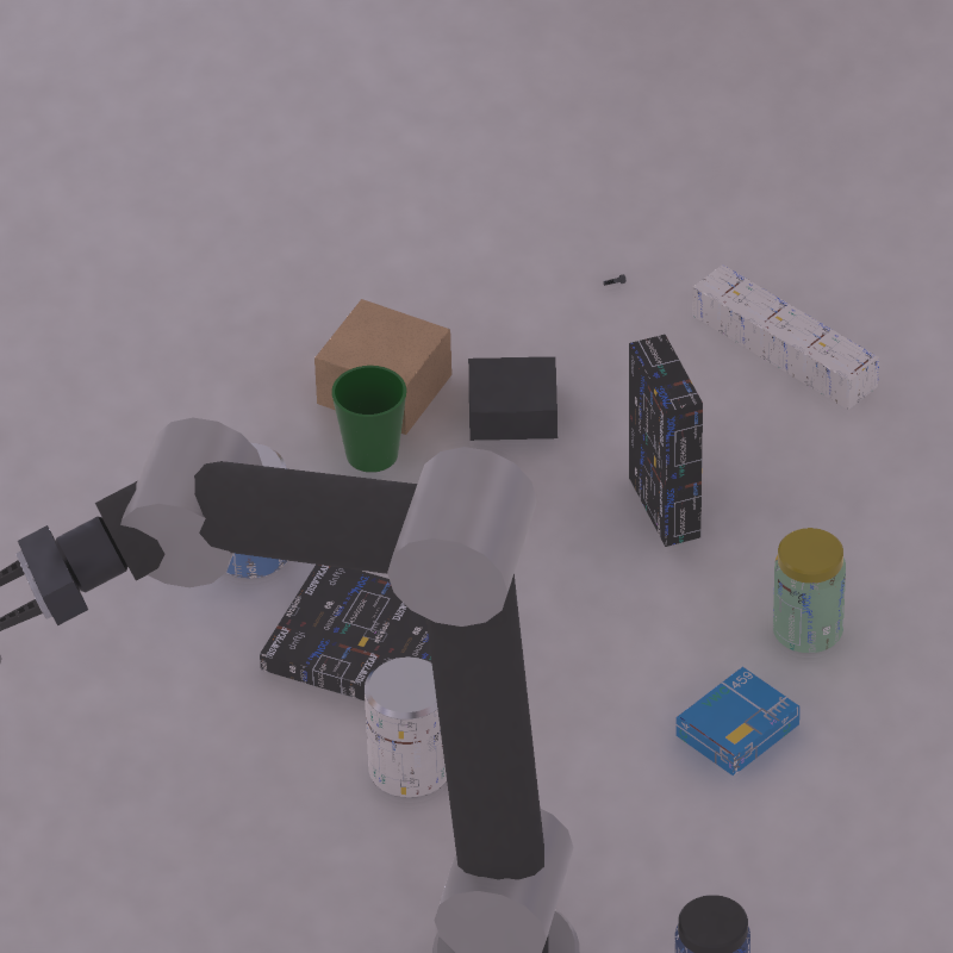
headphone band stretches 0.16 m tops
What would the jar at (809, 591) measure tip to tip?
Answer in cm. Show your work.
Distance: about 455.5 cm
Edges: (807, 652), (811, 528)
Size in the image = sqrt((811 - 807)^2 + (652 - 528)^2) = 124 px
Focal length: about 5060 px
Real size = distance * size in the image / focal length = 455.5 * 124 / 5060 = 11.2 cm
